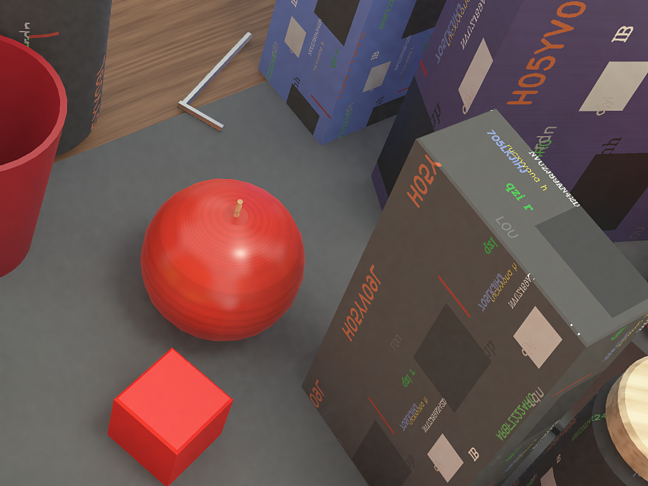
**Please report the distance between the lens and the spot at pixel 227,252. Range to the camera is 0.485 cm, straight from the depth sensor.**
It looks closer to 0.485 m, so I'd double-check that 0.485 cm.

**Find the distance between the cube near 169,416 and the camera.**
The depth is 0.466 m.

